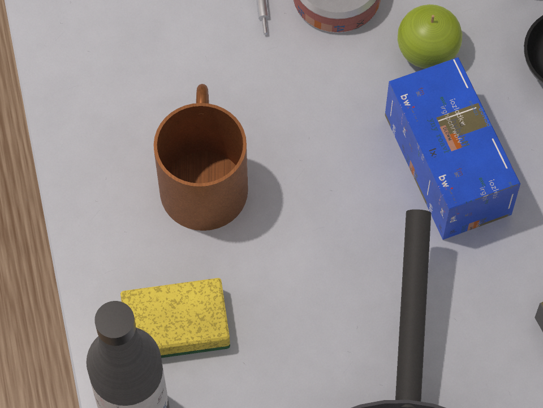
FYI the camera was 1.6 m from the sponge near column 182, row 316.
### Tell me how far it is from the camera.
1.6 m.

